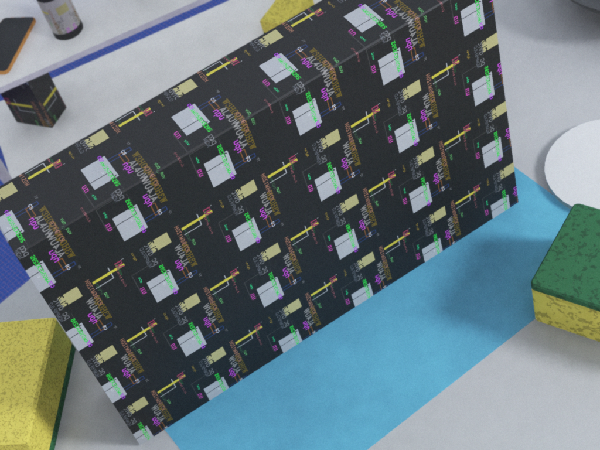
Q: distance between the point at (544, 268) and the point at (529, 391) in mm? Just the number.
73

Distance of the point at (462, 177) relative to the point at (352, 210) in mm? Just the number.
82

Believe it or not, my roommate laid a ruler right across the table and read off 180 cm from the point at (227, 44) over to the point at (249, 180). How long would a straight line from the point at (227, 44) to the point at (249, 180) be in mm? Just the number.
1800

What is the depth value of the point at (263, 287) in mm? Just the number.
691

